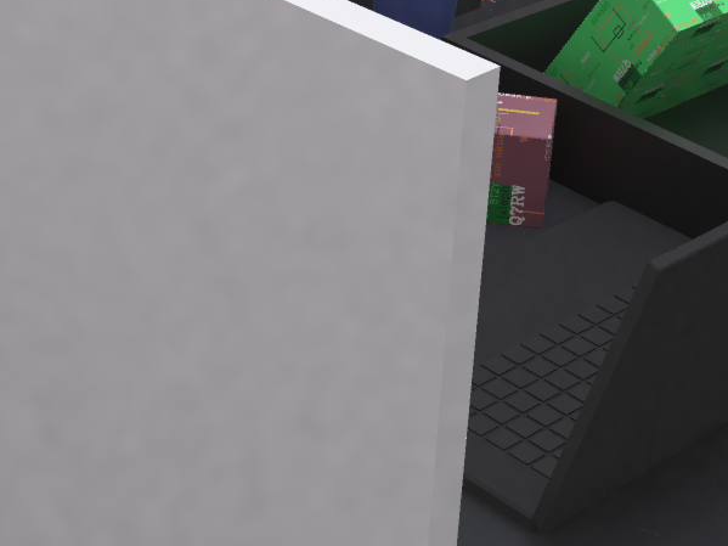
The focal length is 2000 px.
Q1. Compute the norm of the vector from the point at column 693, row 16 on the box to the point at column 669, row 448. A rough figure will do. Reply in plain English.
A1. Roughly 0.41 metres in a straight line.

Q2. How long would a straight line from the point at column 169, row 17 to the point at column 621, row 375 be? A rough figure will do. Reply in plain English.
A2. 0.34 metres or so.

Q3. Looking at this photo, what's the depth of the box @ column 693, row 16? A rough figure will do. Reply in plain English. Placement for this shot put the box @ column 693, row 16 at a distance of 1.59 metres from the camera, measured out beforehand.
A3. It's 1.59 metres.

